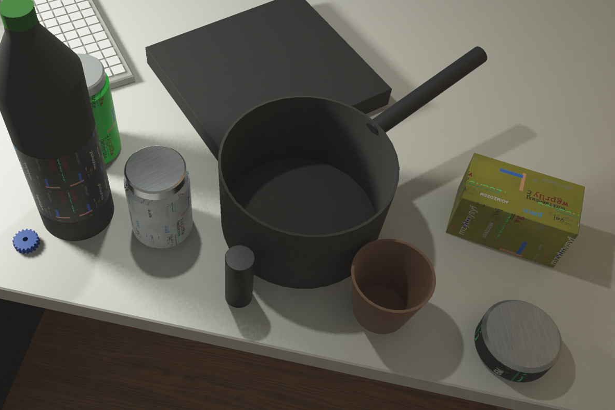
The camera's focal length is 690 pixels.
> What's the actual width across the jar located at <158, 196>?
approx. 70 mm
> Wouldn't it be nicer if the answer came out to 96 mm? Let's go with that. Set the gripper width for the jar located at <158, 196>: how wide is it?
approx. 70 mm
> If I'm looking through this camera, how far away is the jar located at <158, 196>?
approx. 742 mm
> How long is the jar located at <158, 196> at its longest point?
approx. 124 mm
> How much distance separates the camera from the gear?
approx. 818 mm
